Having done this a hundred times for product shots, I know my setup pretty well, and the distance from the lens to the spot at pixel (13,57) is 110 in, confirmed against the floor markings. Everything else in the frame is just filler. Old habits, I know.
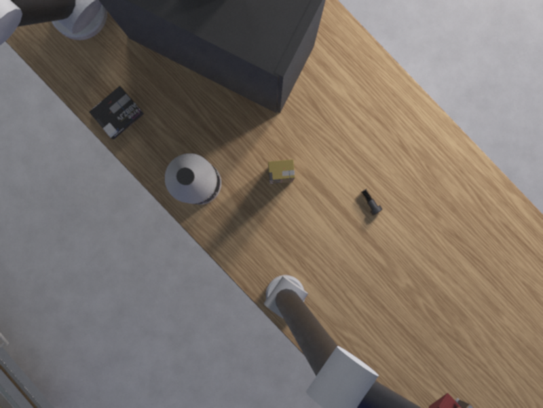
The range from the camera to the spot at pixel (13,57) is 110 in.
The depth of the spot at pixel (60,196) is 109.8 in.
